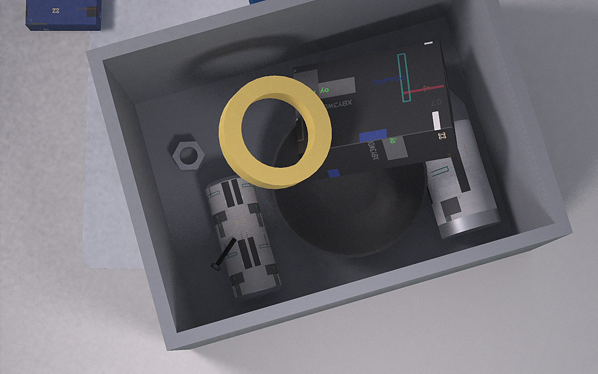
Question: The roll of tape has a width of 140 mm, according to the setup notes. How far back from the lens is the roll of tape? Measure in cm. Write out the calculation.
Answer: True span = 14.0 cm (from the question)
Edge pixels: (230, 166), (319, 98)
Span in pixels = sqrt((319 - 230)^2 + (166 - 98)^2) = 112 px
Focal length ≈ 1190 px
Distance = focal length * true span / span in pixels = 1190 * 14.0 / 112 = 148.8 cm
